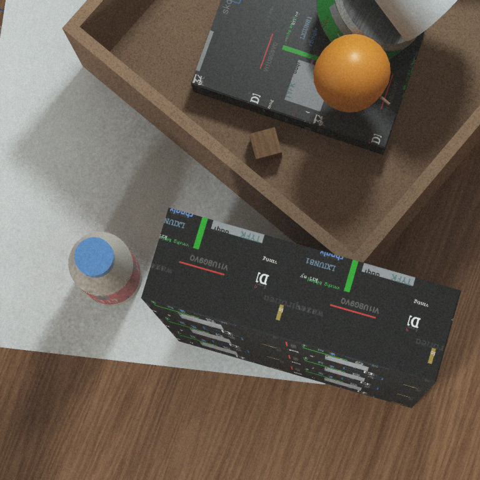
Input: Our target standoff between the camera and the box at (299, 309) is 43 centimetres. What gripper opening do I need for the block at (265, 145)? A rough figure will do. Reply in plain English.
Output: Just about 2 centimetres.
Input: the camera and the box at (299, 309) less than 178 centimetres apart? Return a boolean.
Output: True
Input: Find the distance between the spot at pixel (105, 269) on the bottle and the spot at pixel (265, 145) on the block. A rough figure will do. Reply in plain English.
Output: They're about 19 centimetres apart.
